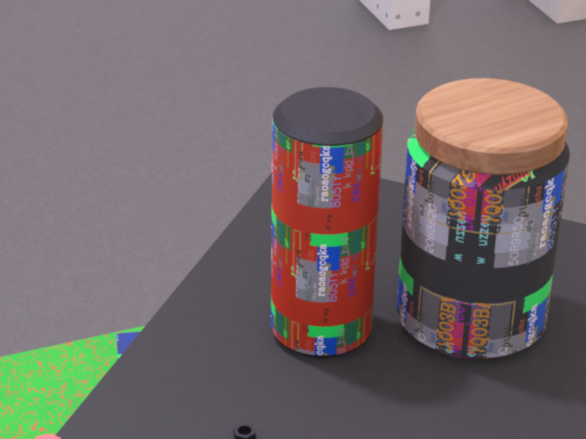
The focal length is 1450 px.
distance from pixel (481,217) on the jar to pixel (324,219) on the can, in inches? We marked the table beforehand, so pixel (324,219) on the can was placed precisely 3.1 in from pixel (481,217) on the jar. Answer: 3.1 in
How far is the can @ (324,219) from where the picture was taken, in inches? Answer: 28.7 in
